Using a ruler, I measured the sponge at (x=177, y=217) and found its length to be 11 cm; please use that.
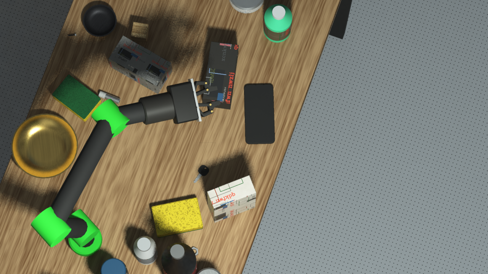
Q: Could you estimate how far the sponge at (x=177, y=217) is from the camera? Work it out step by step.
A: Real size ≈ 11.0 cm (your figure)
Opposite edges: (154, 222), (200, 212)
Apparent size = √((200 - 154)² + (222 - 212)²) = 47 px
Focal length ≈ 1850 px
Depth = focal length × real size / apparent size = 1850 × 11.0 / 47 = 433.0 cm
